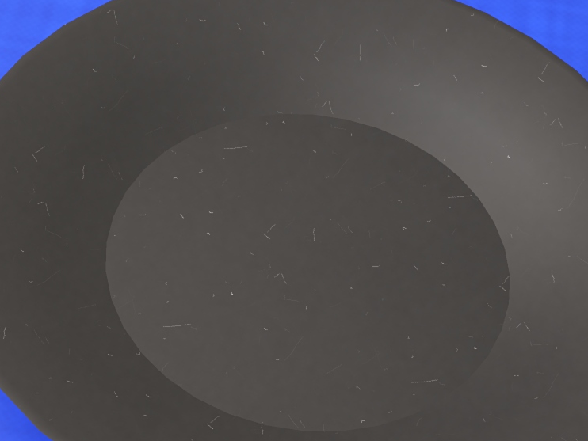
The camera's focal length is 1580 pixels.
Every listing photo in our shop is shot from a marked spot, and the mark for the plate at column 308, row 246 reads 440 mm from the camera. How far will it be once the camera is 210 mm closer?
230 mm.
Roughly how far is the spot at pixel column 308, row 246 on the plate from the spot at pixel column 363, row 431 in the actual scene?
Around 62 mm.
